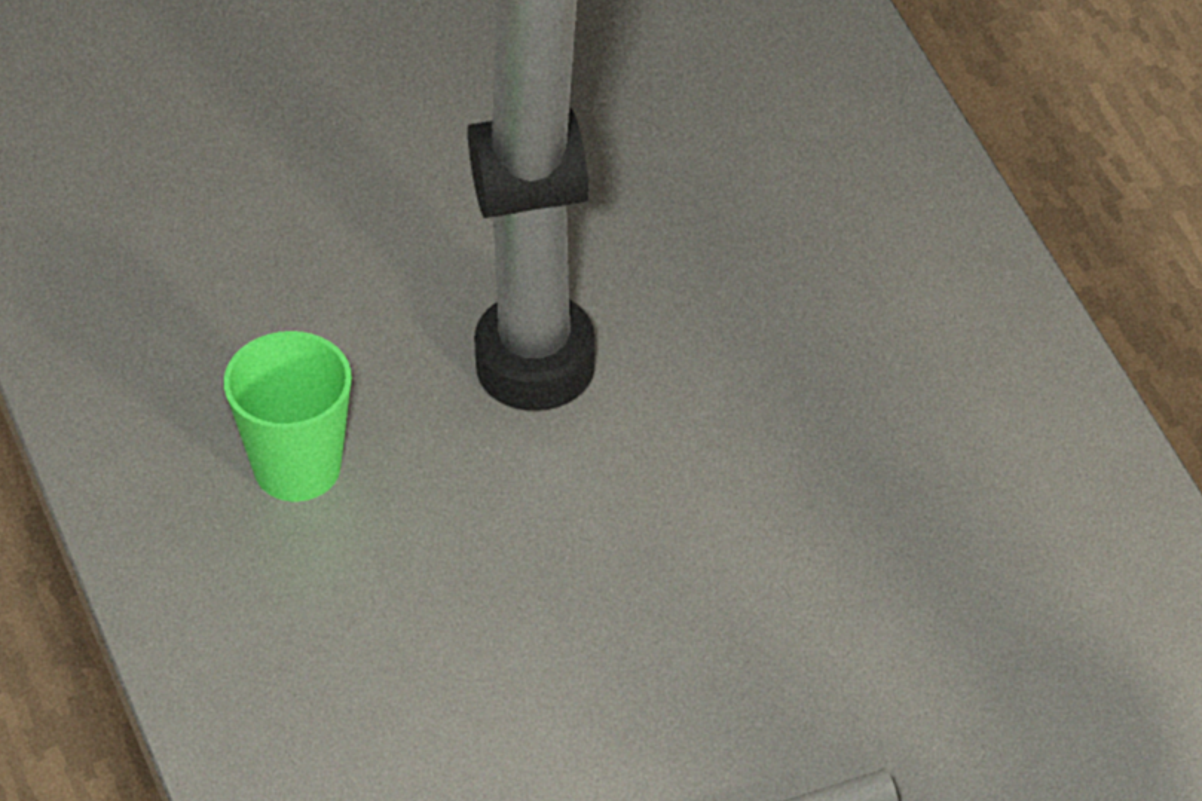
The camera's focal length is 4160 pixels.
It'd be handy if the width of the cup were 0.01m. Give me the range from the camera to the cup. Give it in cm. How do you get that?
Actual size ≈ 6.3 cm
Edge pixels: (234, 416), (345, 416)
Size in pixels = 345 - 234 = 111 px
Depth = focal length × actual size / size in pixels = 4160 × 6.3 / 111 = 236.1 cm
